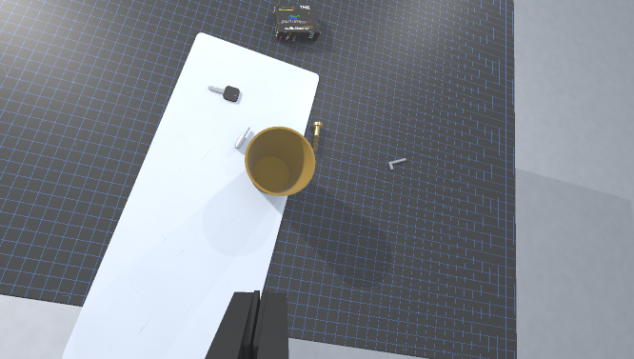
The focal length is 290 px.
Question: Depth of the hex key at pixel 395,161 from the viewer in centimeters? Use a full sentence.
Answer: In camera coordinates, the hex key at pixel 395,161 has a depth of 50.9 cm.

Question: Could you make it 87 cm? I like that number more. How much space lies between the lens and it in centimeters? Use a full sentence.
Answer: Measured from the camera, the hex key at pixel 395,161 is 50.9 cm away.

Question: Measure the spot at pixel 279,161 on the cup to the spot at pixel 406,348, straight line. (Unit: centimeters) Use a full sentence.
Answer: As the crow flies, the spot at pixel 279,161 on the cup to the spot at pixel 406,348 is 33.7 cm.

